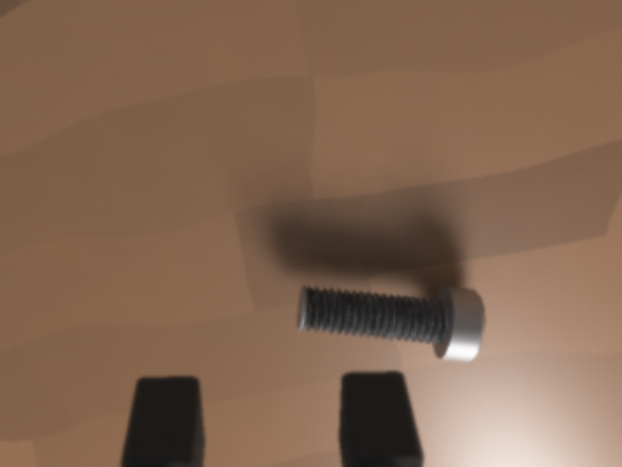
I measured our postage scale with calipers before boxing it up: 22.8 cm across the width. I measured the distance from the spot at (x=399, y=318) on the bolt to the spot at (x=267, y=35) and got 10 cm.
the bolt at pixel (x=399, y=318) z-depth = 24.2 cm
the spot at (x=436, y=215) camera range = 24.2 cm
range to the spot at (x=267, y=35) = 20.9 cm
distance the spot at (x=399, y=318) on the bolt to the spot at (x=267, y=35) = 10 cm
